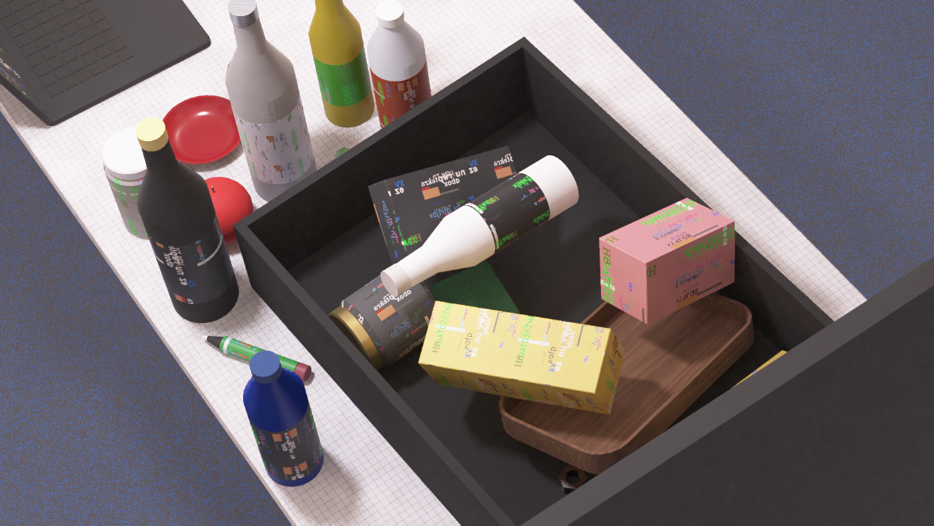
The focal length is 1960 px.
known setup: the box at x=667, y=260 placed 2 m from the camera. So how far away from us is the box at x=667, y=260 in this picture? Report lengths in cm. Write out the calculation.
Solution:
Distance from the camera = 200.0 cm (as stated)
So the depth is 200.0 cm.
